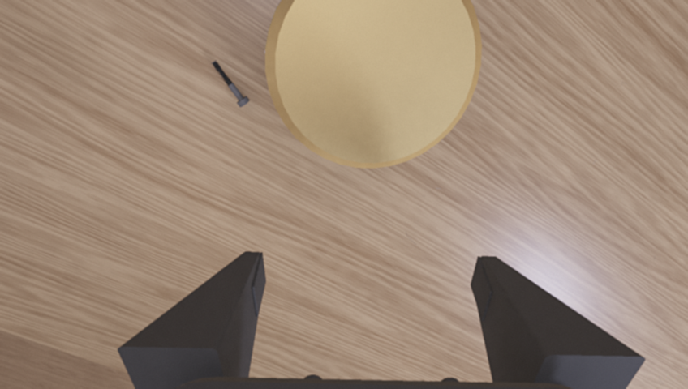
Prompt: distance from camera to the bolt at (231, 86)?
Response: about 0.189 meters

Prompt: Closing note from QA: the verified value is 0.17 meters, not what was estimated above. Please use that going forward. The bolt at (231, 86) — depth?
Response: 0.17 meters

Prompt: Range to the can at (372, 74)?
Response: about 0.146 meters

